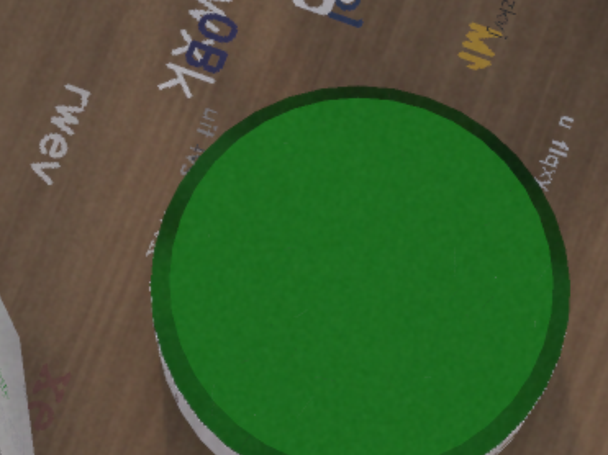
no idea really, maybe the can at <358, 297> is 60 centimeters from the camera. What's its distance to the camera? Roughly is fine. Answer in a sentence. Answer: The can at <358, 297> sits 45 centimeters from the camera.
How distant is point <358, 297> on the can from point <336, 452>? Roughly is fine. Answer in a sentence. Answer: Going straight from point <358, 297> on the can to point <336, 452> covers 3 centimeters.
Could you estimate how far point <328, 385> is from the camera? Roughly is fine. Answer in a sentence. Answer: Point <328, 385> sits 45 centimeters from the camera.
